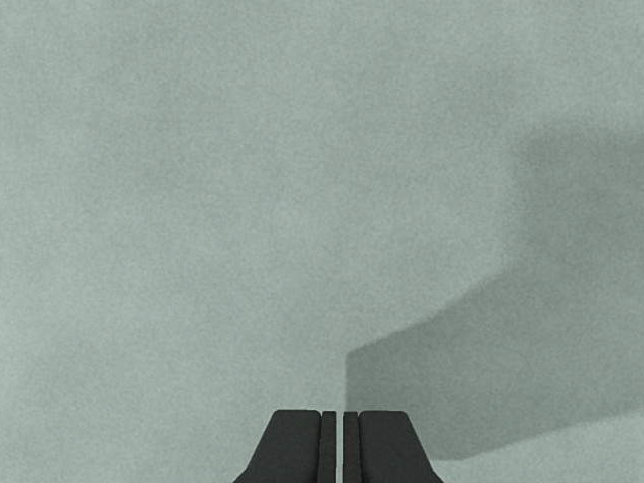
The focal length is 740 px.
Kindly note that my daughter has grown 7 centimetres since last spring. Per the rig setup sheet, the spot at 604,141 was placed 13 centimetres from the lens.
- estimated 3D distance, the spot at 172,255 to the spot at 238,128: 3 centimetres
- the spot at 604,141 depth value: 13 centimetres
